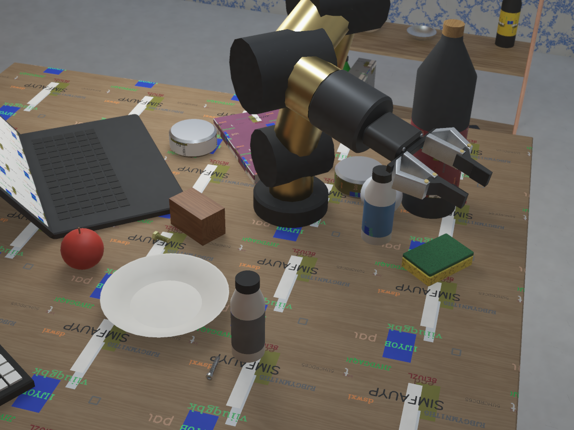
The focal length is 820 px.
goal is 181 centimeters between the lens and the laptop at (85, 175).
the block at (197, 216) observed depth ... 122 centimeters.
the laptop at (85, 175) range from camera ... 138 centimeters.
